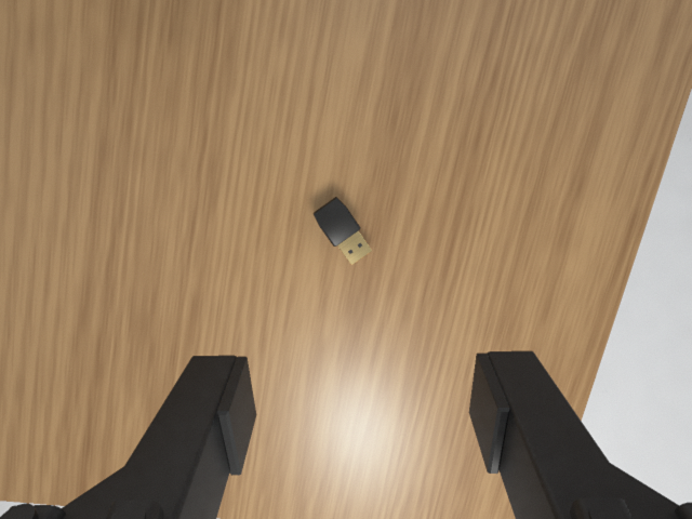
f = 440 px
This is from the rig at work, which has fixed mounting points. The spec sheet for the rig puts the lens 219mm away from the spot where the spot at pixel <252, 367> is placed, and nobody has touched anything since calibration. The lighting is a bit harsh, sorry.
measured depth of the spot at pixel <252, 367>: 219mm.
